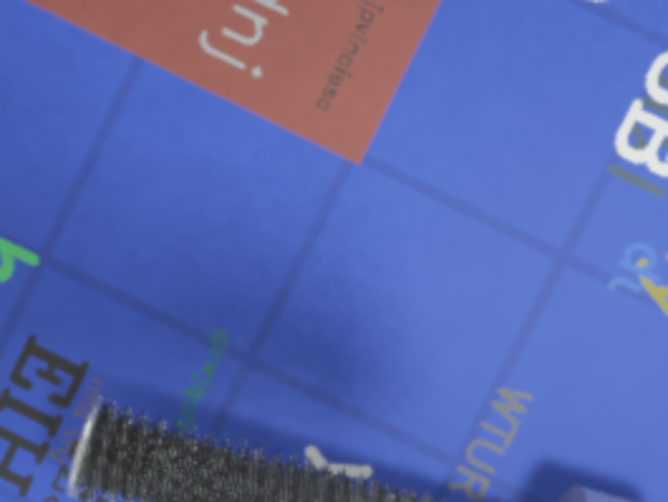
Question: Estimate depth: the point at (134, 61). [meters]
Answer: ~0.278 m

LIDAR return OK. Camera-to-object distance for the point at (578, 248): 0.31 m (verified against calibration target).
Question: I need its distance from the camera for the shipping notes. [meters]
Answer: 0.31 m

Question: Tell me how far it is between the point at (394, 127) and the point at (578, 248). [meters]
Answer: ~0.047 m

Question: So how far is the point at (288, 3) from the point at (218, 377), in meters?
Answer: ~0.081 m

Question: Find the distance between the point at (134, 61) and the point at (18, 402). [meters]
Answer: ~0.078 m

